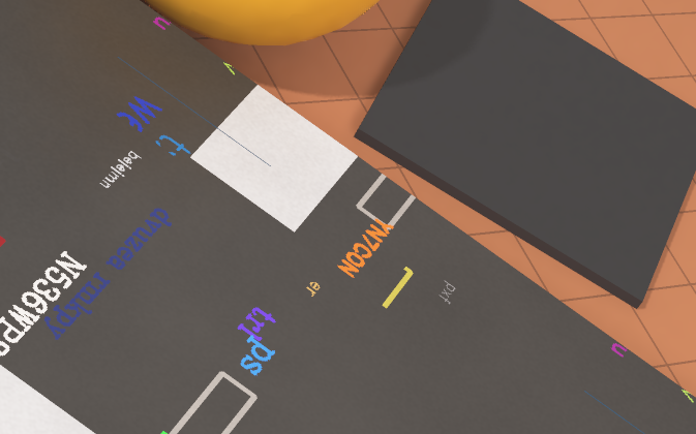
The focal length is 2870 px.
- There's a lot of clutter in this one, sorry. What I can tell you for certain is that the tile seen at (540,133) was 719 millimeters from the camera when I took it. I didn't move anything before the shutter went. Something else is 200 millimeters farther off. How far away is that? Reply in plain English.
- That comes to 919 millimeters.
